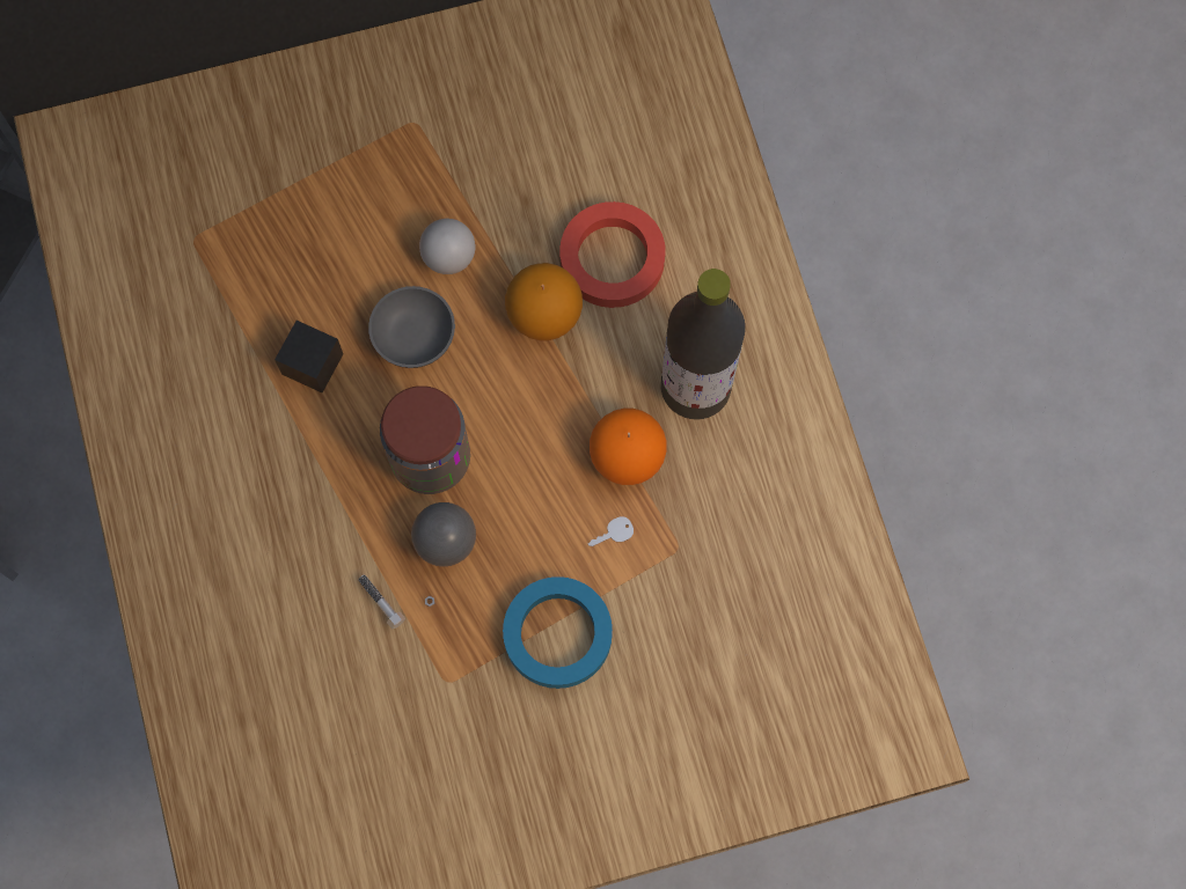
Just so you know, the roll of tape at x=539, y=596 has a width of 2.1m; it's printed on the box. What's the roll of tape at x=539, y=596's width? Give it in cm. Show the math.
2.1m can't be right, so I'll go by the picture.
Distance ≈ 192.1 cm
Edge pixels: (518, 671), (595, 594)
Size in pixels = √((595 − 518)² + (671 − 594)²) = 109 px
Focal length ≈ 1880 px
True size = distance × size in pixels ÷ focal length = 192.1 × 109 ÷ 1880 = 11.1 cm
